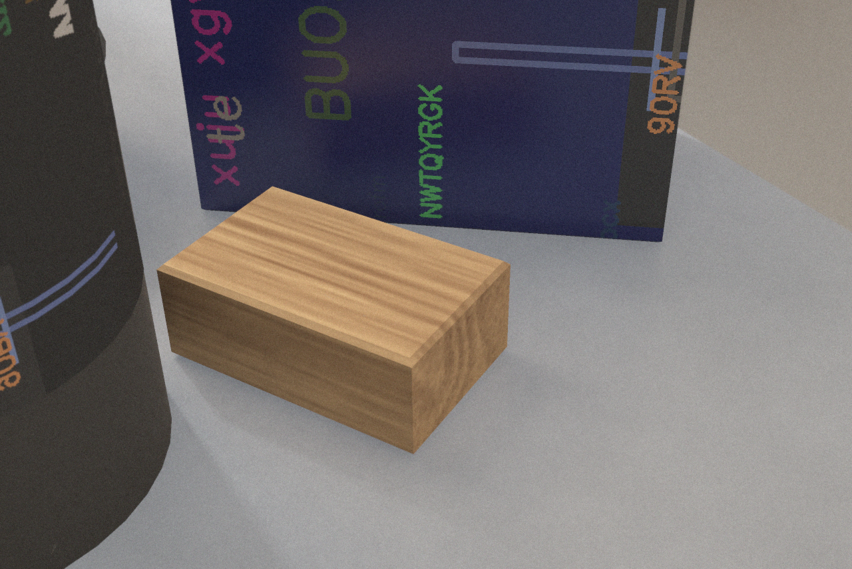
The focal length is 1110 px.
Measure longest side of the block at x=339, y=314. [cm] 7.3
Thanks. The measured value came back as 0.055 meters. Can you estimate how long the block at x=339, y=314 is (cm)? 5.5
